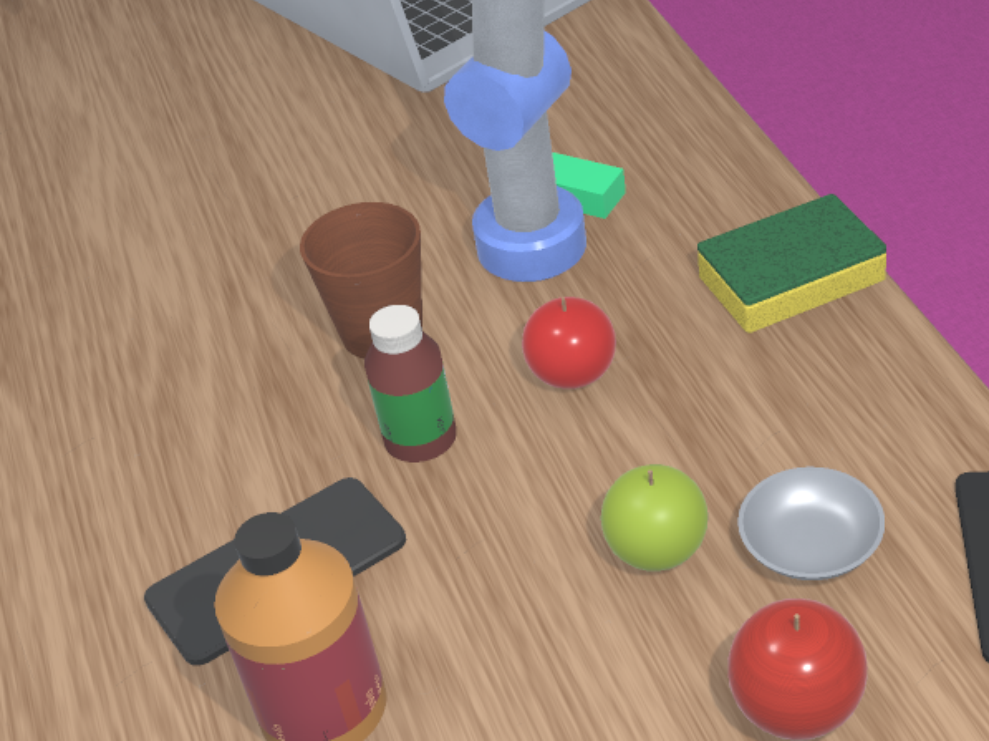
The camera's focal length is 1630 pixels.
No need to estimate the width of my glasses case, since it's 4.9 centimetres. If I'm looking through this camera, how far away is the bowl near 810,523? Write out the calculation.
Physical span ≈ 8.5 cm
Opposite edges: (738, 523), (883, 523)
Span in pixels = 883 - 738 = 145 px
Distance = focal length · physical span / span in pixels = 1630 · 8.5 / 145 = 95.6 cm
